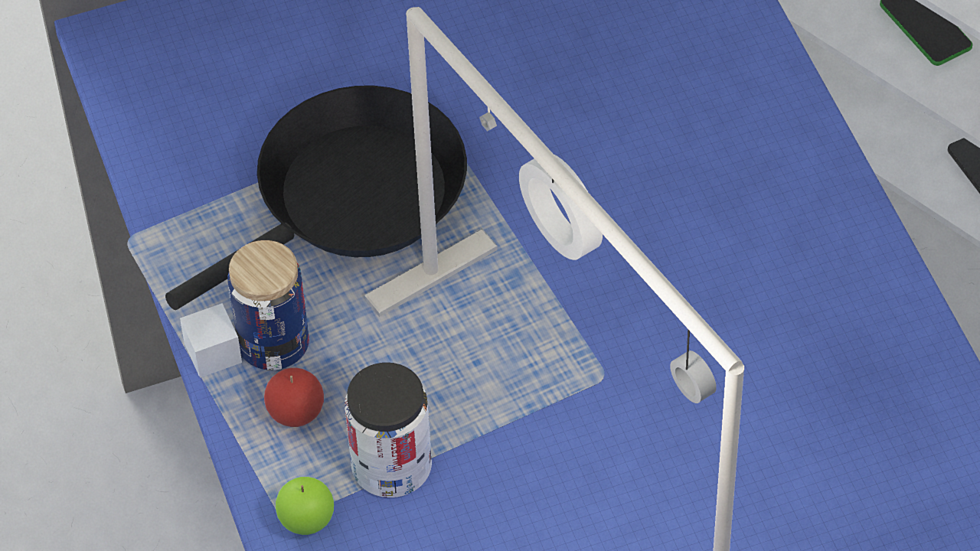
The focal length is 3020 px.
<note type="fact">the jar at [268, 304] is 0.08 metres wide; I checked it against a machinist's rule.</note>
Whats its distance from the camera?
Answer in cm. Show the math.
True span ≈ 8.0 cm (from the question)
Opposite edges: (232, 309), (304, 300)
Span in pixels = √((304 − 232)² + (309 − 300)²) = 73 px
Distance from the camera = focal length × true span / span in pixels = 3020 × 8.0 / 73 = 331.0 cm
